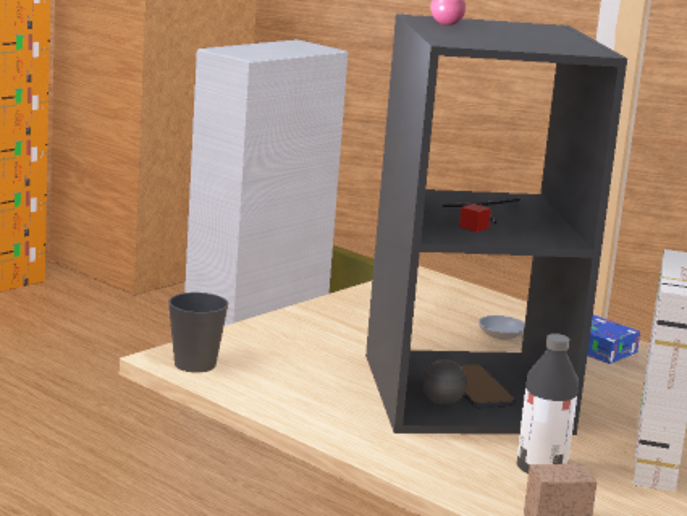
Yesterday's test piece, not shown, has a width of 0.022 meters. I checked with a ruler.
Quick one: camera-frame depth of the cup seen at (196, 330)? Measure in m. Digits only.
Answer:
2.08
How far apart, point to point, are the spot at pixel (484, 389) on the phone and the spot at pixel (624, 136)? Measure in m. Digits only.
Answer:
1.34
